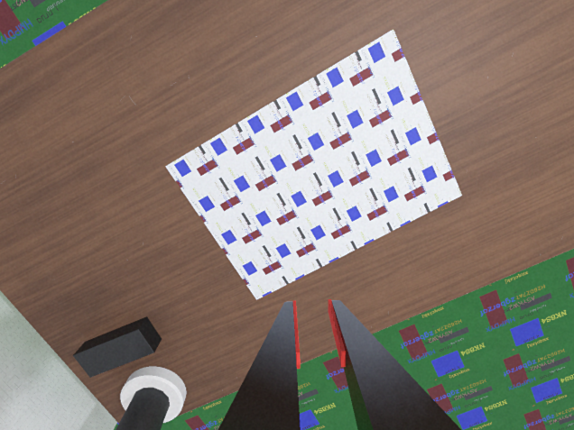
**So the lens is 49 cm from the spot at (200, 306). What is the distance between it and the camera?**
49 cm

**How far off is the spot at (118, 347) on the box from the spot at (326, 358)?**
about 118.5 cm

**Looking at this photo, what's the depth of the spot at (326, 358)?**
about 147.7 cm

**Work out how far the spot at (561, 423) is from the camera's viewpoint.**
about 161 cm

